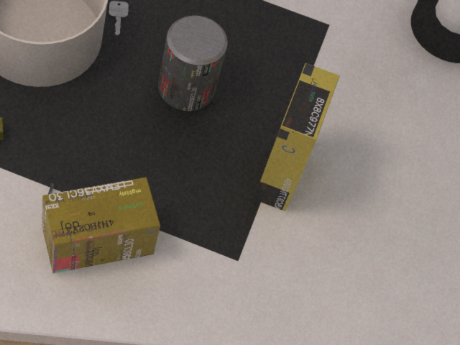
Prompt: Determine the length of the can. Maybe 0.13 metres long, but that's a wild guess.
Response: 0.12 metres

